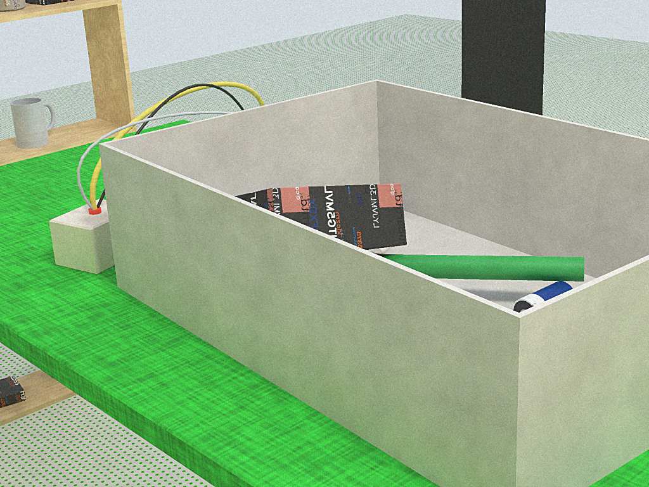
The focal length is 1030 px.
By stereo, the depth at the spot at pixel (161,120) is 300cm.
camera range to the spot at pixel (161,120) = 300cm.
